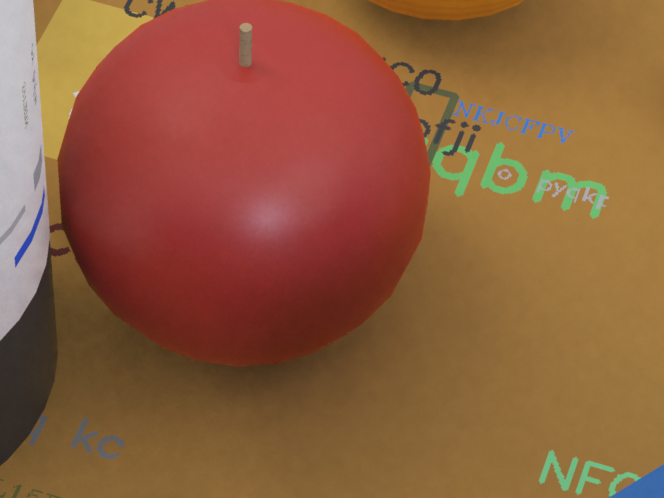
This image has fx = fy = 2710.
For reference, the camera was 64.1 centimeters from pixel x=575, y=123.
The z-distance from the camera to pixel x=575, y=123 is 64.1 centimeters.
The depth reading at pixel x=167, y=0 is 66.2 centimeters.
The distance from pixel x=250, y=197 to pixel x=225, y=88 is 2.3 centimeters.
